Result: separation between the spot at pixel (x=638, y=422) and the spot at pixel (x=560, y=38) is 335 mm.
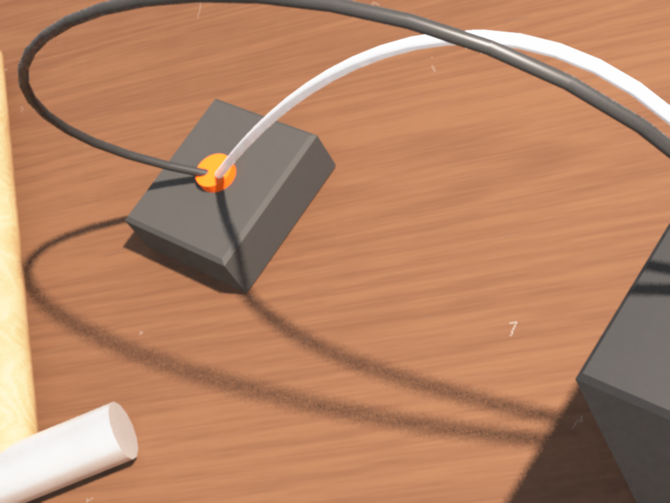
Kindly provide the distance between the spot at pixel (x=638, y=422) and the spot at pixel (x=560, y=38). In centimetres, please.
33.5
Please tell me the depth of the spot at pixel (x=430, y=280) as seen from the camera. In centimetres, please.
73.5
